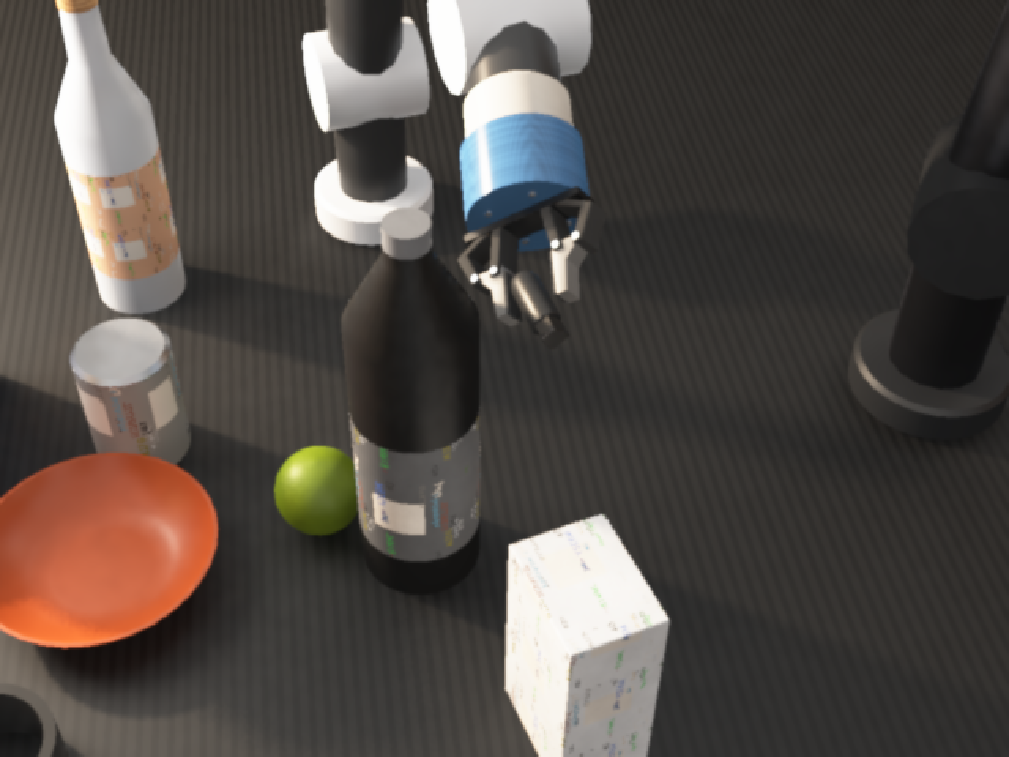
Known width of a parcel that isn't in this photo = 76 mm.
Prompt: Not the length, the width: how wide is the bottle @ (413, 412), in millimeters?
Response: ~84 mm

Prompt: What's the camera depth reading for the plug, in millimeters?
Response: ~843 mm

